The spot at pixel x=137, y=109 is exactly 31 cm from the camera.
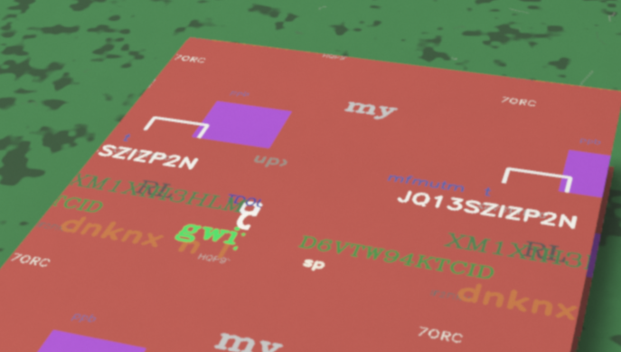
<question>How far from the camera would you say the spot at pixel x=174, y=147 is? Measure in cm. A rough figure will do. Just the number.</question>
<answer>29</answer>
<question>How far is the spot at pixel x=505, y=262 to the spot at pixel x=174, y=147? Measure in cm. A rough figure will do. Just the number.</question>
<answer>9</answer>
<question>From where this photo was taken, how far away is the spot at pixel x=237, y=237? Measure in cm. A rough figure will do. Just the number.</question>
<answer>26</answer>
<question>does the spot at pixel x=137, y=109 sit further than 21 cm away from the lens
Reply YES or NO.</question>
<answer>YES</answer>
